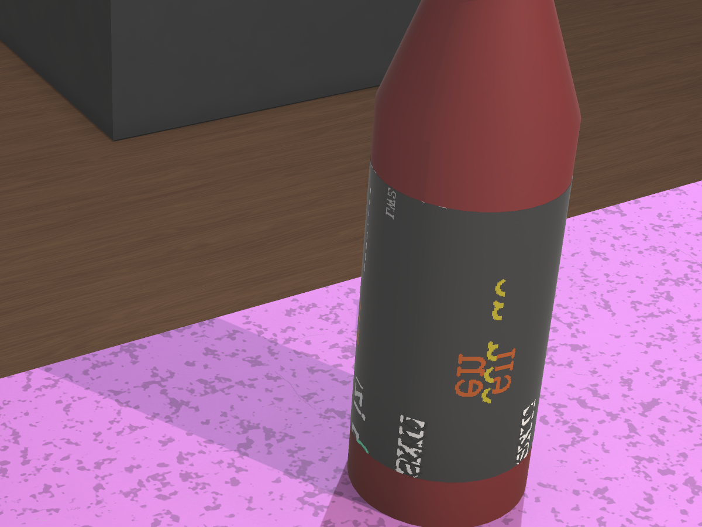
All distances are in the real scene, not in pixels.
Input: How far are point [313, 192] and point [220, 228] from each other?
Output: Roughly 17.4 cm.
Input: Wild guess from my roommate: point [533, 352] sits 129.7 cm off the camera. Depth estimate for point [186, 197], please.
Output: Roughly 217.3 cm.
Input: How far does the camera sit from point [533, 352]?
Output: Around 37.2 cm.
